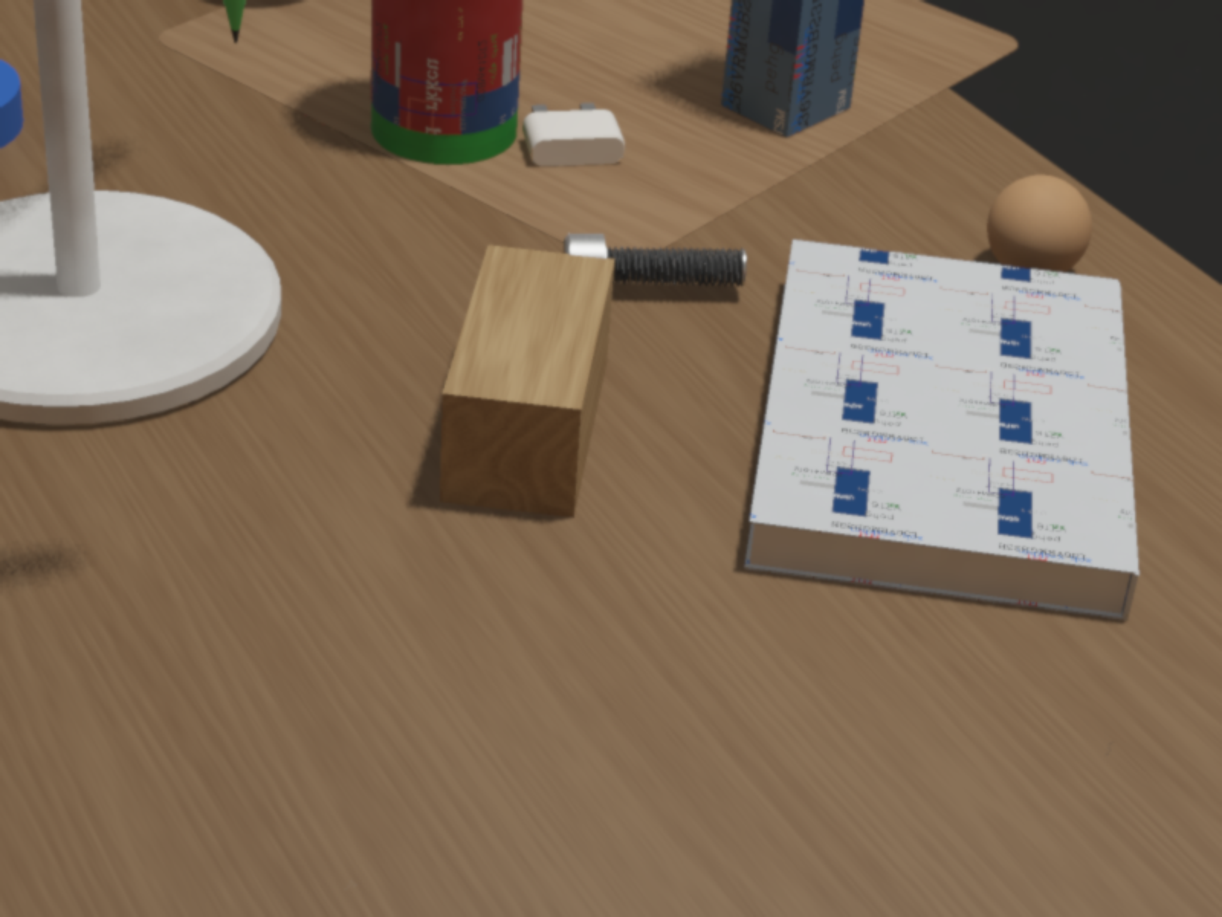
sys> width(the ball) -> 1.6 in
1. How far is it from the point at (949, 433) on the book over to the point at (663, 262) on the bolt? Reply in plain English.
I get 5.9 in.
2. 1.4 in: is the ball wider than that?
yes
